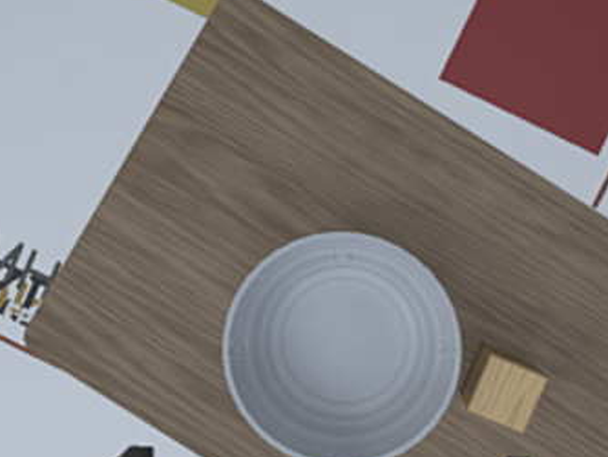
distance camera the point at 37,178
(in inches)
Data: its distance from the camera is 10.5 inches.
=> 10.5
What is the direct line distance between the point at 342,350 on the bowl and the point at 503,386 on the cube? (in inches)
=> 2.8
